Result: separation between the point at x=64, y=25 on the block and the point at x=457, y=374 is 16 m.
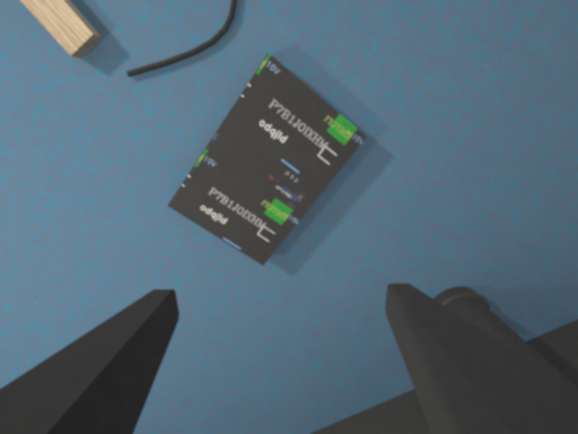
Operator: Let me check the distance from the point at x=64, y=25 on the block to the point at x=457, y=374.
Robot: I think there's been a mix-up: it looks like 15.7 inches, not 16 m.
